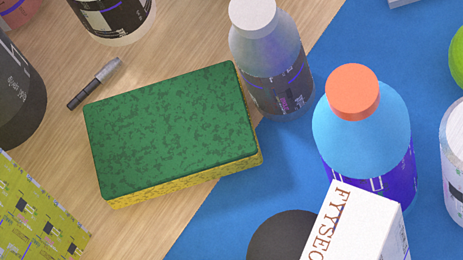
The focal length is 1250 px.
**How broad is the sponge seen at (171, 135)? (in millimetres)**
The sponge seen at (171, 135): about 77 mm.

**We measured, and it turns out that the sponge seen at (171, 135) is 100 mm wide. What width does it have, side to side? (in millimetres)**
Using the given value, 100 mm.

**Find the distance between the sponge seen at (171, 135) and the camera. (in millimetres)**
Depth: 1131 mm.

